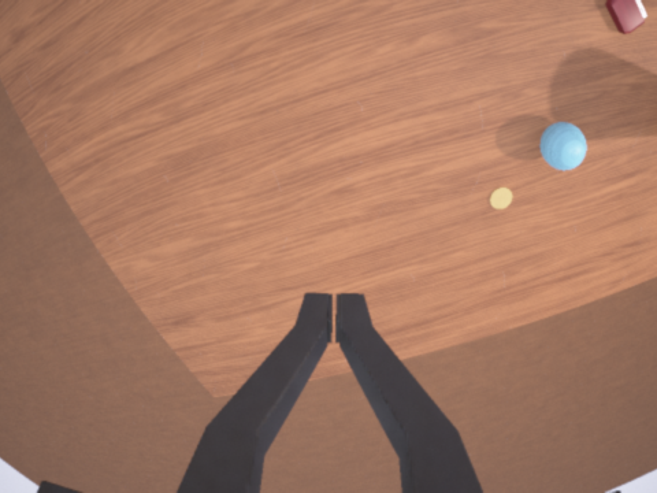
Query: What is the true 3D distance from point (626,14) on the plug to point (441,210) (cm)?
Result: 24
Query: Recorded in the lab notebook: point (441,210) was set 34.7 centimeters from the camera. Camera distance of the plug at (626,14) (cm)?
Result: 22.9
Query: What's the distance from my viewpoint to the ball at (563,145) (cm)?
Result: 27.3
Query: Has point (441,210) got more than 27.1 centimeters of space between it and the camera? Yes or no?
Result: Yes.
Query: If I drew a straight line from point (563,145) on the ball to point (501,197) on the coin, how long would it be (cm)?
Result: 7.8
